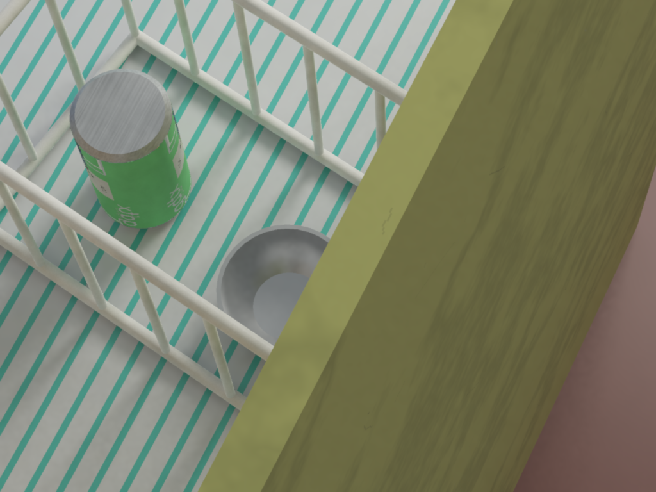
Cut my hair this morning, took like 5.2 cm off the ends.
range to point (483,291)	104.7 cm
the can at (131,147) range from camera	119.8 cm
